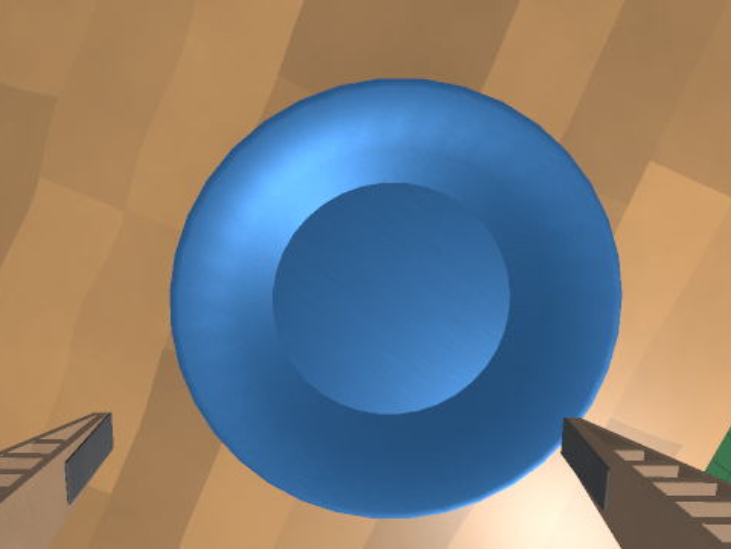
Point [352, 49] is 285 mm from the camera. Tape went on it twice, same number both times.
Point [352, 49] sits 285 mm from the camera.
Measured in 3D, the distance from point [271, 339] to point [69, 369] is 104 mm.
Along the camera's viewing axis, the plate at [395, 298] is 302 mm out.
